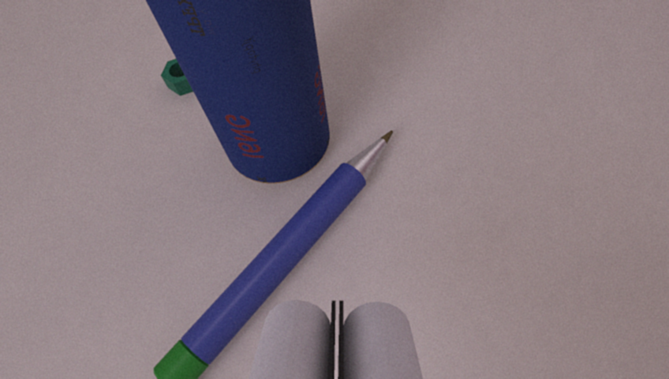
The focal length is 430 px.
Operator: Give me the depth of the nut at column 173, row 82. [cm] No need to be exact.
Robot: 23 cm
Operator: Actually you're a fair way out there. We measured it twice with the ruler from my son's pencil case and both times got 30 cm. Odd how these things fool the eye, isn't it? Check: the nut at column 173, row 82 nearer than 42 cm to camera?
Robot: Yes
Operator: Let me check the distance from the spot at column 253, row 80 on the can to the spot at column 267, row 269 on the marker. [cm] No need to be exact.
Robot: 9 cm
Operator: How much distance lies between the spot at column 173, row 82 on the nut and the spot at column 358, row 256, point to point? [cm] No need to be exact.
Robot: 18 cm
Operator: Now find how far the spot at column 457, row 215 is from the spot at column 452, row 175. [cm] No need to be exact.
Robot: 3 cm
